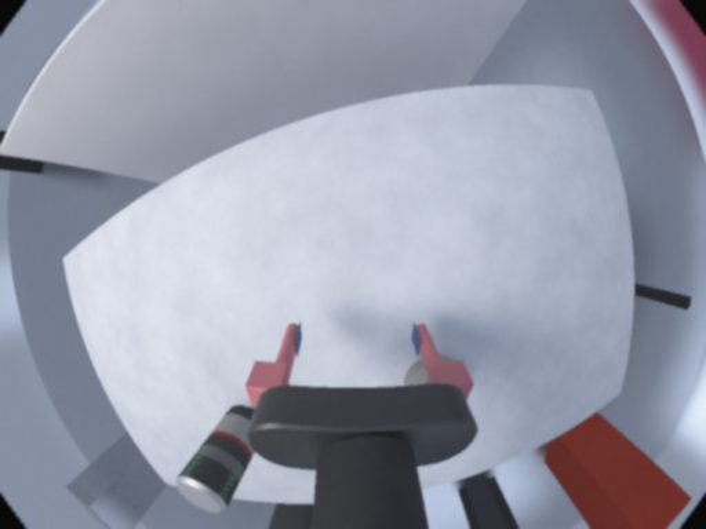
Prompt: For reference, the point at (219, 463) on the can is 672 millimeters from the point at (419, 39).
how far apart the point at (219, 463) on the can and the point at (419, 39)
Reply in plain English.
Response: A string stretched from the point at (219, 463) on the can to the point at (419, 39) would measure 672 millimeters.

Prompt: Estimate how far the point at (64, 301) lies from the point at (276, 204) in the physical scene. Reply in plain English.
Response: Going straight from the point at (276, 204) to the point at (64, 301) covers 2561 millimeters.

